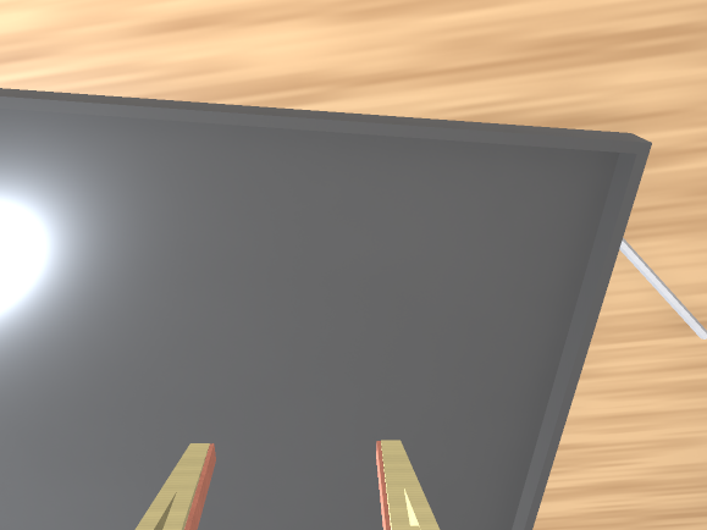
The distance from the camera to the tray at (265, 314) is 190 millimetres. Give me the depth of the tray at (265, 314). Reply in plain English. The camera depth at the tray at (265, 314) is 190 millimetres.
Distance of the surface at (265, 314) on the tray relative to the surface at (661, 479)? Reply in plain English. The straight-line distance between the surface at (265, 314) on the tray and the surface at (661, 479) is 176 millimetres.
